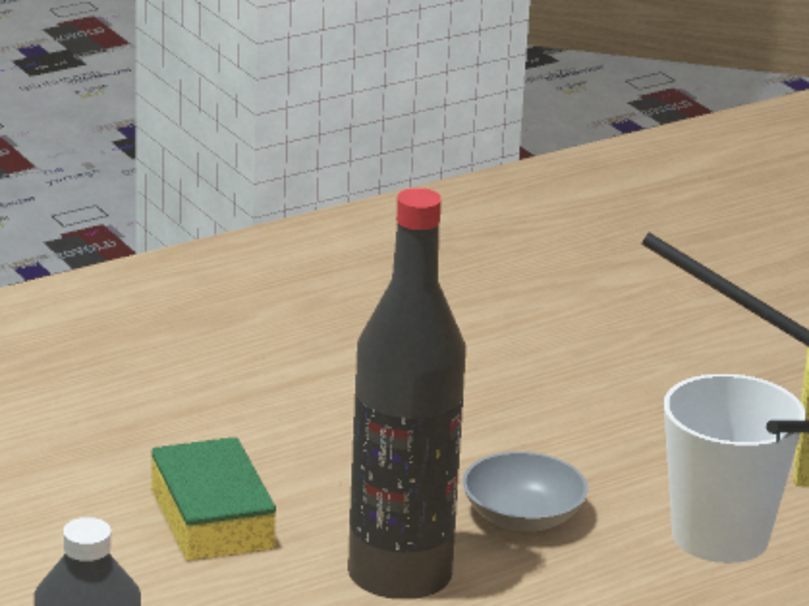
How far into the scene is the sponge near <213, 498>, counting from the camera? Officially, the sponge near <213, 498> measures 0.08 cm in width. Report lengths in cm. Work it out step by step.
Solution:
0.08 cm can't be right, so I'll go by the picture.
True span ~ 7.9 cm
Opposite edges: (161, 505), (266, 490)
Span in pixels = sqrt((266 - 161)**2 + (505 - 490)**2) = 106 px
Focal length ~ 2990 px
Distance = focal length * true span / span in pixels = 2990 * 7.9 / 106 = 222.8 cm
